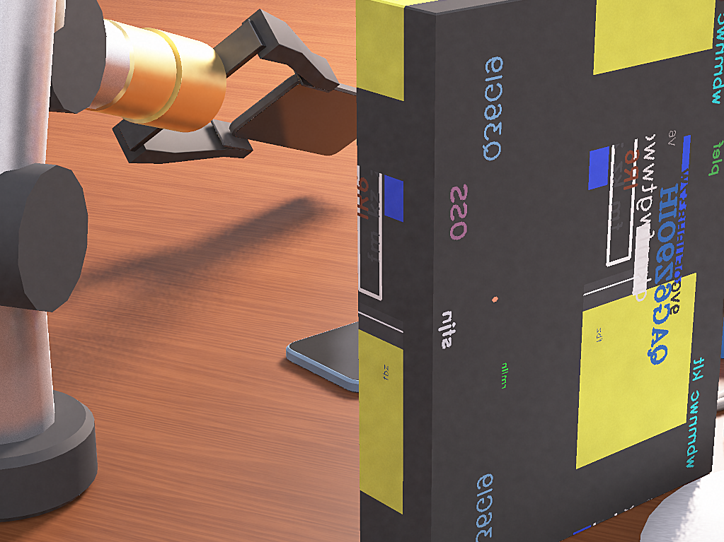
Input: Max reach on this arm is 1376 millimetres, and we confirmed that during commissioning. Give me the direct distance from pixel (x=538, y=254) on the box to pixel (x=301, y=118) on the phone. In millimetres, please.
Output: roughly 519 millimetres
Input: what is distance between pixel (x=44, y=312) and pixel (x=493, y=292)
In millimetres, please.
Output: roughly 240 millimetres
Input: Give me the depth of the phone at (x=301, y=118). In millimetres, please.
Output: roughly 1227 millimetres
